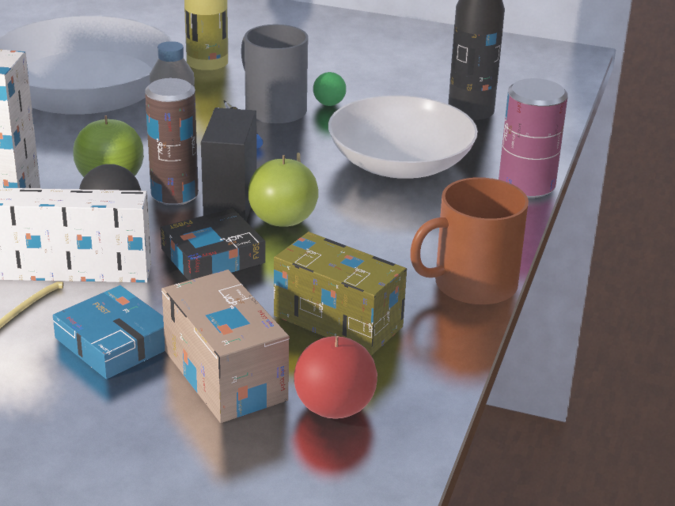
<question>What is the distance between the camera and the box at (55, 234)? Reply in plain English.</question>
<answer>It's about 1.28 m away.</answer>
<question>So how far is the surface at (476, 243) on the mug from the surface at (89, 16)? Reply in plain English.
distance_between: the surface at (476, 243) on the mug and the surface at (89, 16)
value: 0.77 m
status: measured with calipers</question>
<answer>It comes to 0.77 m.</answer>
